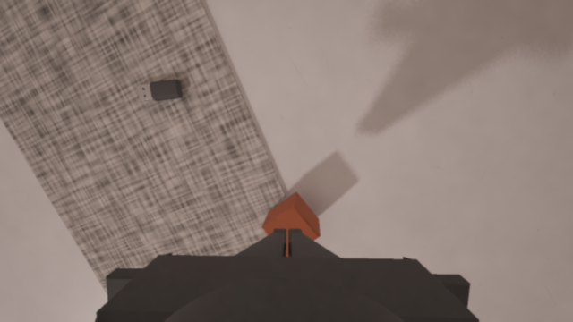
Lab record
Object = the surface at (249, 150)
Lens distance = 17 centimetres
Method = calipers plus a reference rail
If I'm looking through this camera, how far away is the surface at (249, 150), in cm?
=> 17cm.
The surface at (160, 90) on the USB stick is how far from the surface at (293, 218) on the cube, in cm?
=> Approximately 13.1cm.
